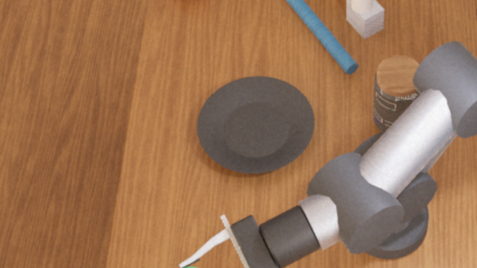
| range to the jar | 1.83 metres |
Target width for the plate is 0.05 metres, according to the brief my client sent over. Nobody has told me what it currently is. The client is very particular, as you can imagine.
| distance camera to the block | 2.02 metres |
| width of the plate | 0.19 metres |
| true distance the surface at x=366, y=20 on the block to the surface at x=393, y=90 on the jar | 0.22 metres |
